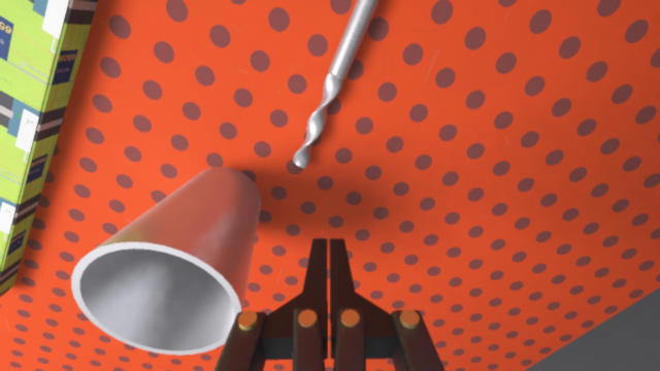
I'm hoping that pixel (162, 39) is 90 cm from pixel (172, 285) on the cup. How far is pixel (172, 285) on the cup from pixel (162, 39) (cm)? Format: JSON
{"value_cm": 13}

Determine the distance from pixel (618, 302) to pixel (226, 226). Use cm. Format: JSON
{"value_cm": 32}

